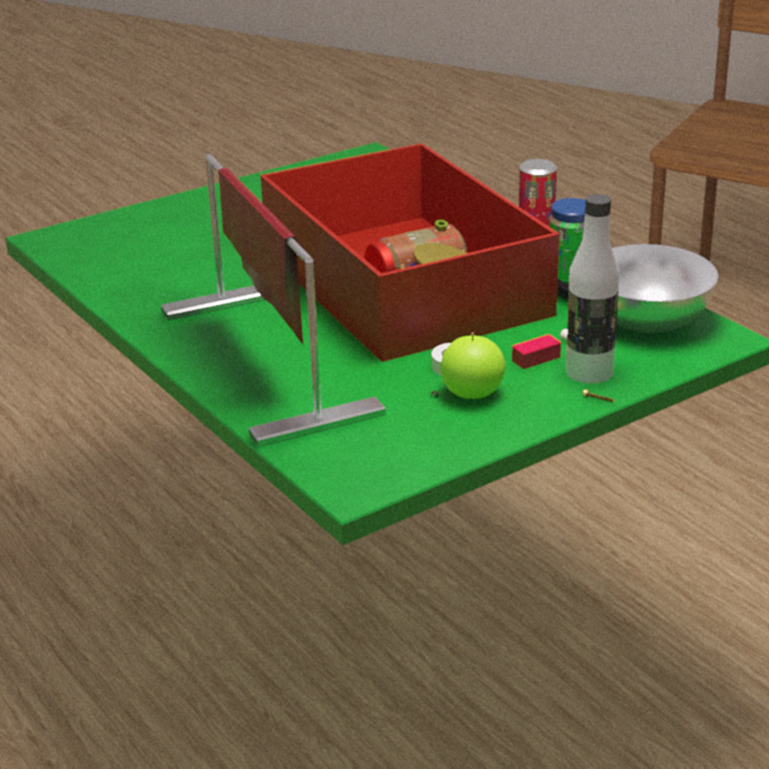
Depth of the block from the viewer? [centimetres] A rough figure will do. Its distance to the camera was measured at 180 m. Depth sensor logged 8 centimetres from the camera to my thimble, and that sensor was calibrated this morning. Roughly 182 centimetres. The 180 m figure must have the wrong number or unit.
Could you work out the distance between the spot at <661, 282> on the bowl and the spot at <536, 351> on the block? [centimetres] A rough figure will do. They're about 26 centimetres apart.
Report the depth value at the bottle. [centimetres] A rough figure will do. Around 173 centimetres.
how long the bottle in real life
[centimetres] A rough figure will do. Roughly 24 centimetres at its longest.
